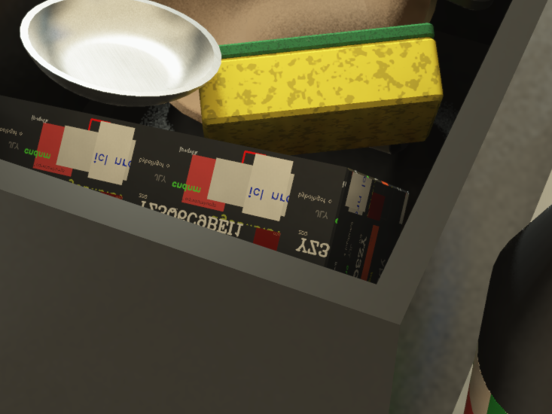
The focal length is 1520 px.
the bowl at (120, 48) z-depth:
25 inches
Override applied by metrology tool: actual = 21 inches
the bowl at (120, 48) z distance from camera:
21 inches
